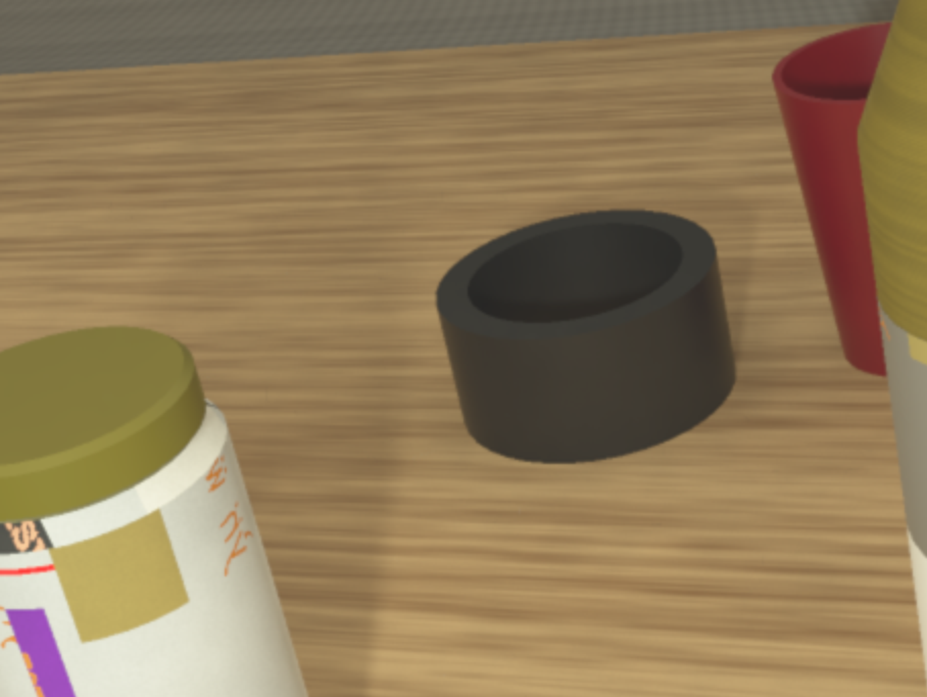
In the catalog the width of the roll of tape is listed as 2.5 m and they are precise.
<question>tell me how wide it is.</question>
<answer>Roughly 0.096 m. The 2.5 m figure must have the wrong number or unit.</answer>
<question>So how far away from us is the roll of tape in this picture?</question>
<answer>0.705 m or so.</answer>
